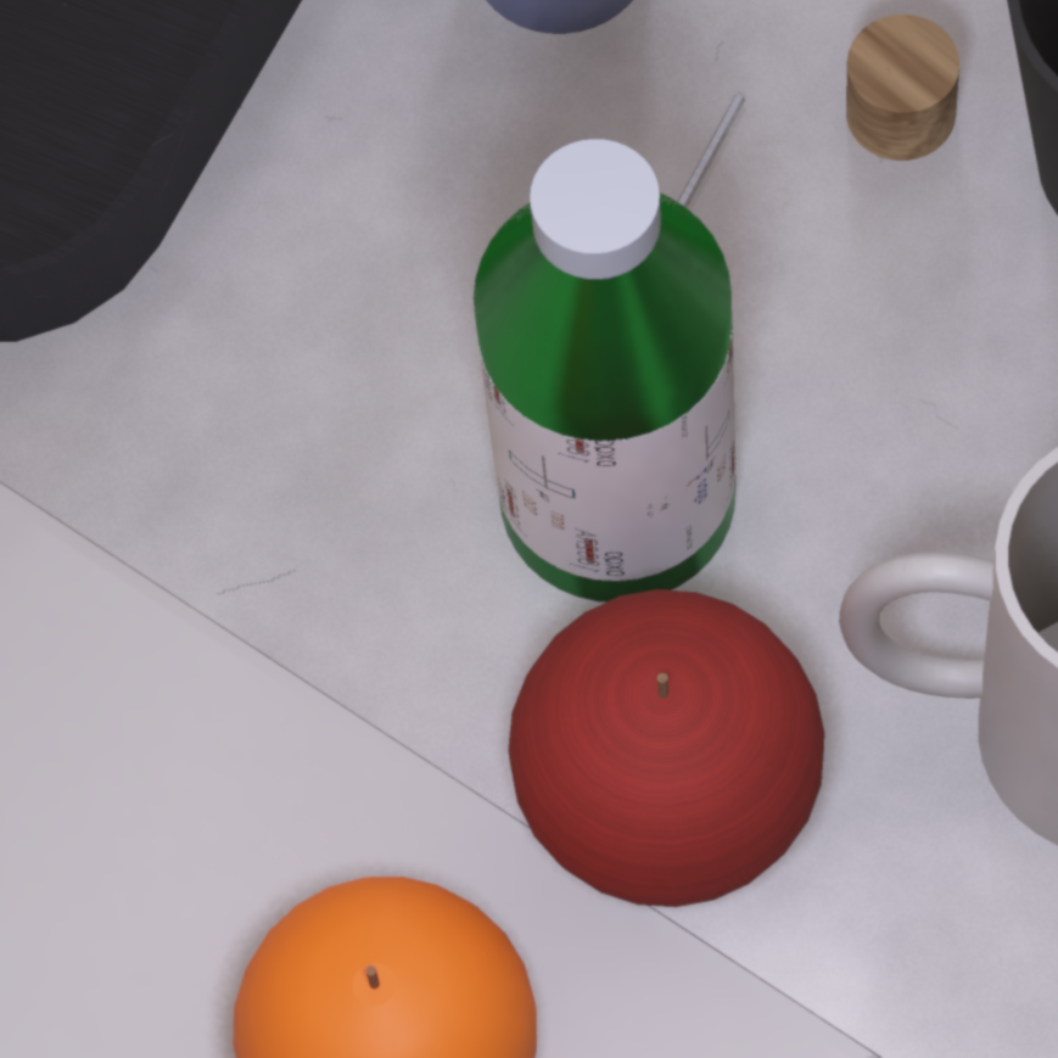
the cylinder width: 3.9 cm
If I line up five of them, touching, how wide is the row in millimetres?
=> 195
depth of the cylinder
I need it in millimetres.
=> 1670
